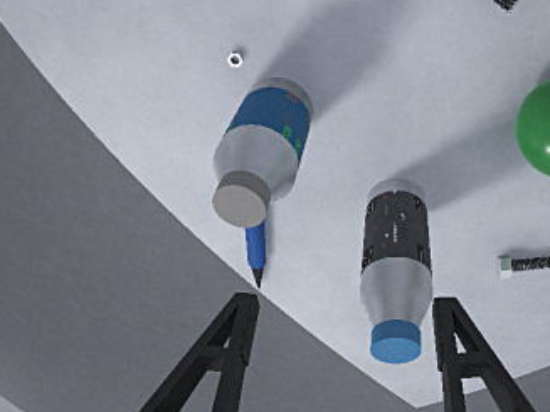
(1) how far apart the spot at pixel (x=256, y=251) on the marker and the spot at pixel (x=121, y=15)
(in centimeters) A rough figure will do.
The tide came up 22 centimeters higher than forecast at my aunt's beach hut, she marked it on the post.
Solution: ~22 centimeters
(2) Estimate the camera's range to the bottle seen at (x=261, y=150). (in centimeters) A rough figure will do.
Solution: ~26 centimeters
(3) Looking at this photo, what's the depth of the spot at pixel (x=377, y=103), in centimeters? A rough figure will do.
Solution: ~31 centimeters
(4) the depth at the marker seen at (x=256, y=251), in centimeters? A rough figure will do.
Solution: ~41 centimeters
